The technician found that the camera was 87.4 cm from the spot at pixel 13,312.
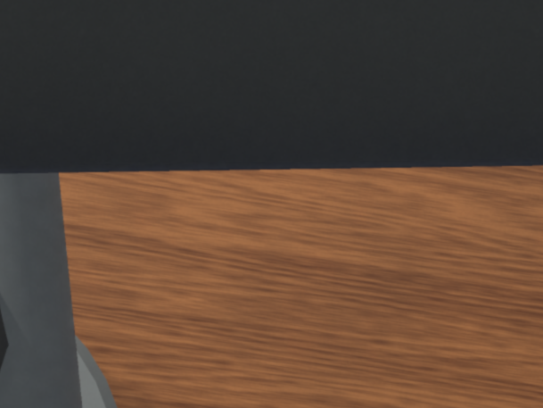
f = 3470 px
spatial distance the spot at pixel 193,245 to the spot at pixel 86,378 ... 6.7 cm
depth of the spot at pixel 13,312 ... 87.4 cm
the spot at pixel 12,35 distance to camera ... 58.5 cm
